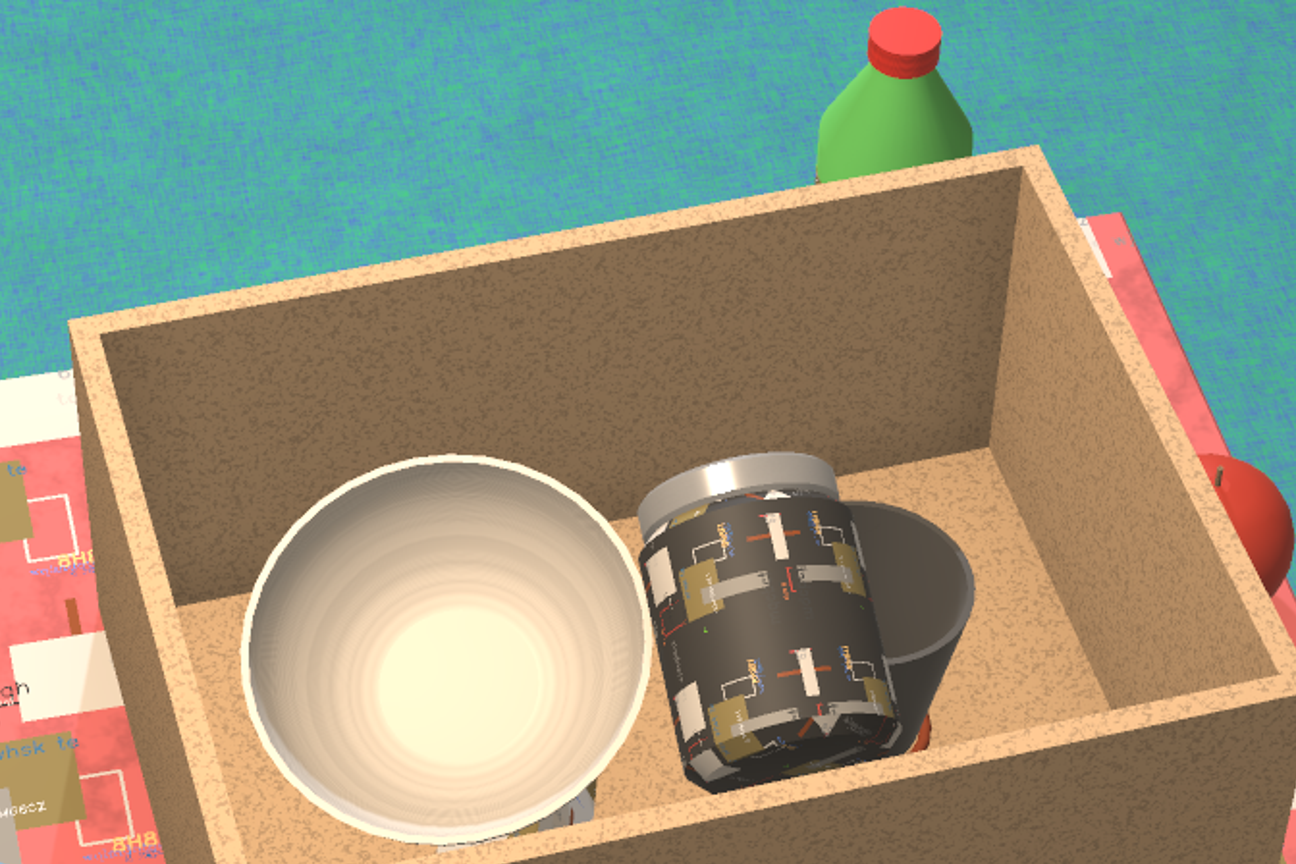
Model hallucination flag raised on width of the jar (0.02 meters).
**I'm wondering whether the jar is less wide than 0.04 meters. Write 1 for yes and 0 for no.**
0

